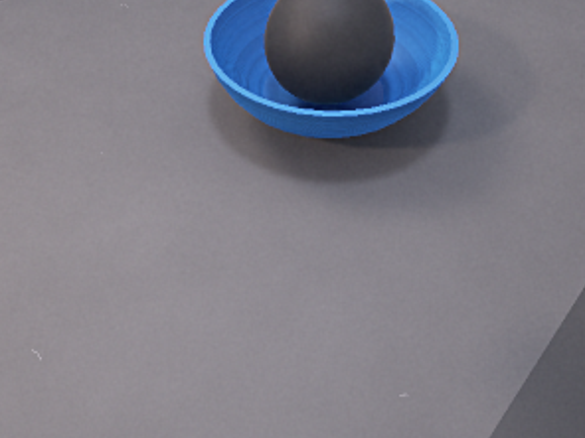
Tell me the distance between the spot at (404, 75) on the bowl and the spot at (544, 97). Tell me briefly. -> ~2.9 inches
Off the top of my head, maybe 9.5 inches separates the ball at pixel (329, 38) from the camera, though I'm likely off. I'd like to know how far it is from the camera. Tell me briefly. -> Approximately 8.7 inches.
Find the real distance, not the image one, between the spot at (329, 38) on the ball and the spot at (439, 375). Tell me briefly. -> Around 5.4 inches.
